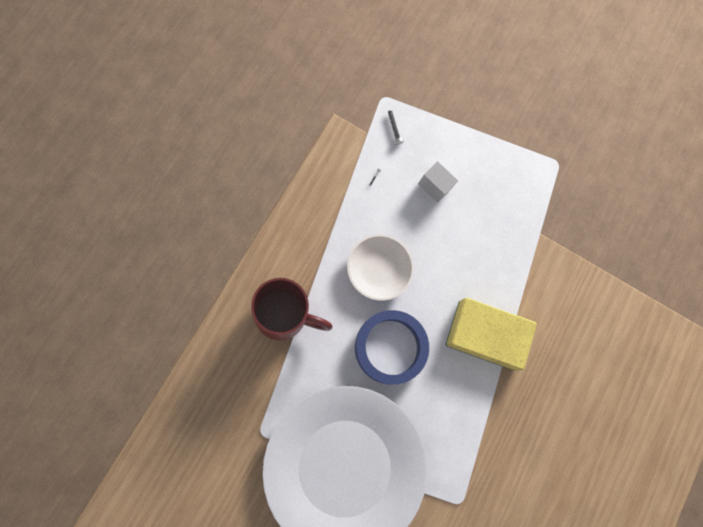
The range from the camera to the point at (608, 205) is 76.8 inches.
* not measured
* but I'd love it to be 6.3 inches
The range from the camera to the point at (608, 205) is 76.8 inches.
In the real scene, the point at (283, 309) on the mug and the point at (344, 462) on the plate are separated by 8.8 inches, point to point.
